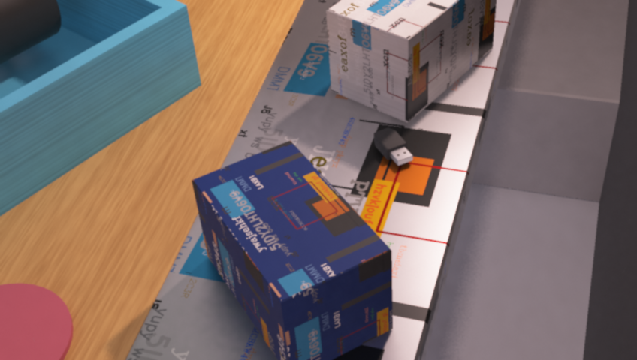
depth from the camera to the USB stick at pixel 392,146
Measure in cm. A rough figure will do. 63
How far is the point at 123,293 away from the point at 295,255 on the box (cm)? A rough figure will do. 14
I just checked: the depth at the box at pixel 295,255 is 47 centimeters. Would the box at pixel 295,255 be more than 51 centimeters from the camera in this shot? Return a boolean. false
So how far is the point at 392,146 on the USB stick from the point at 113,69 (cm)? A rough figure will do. 21
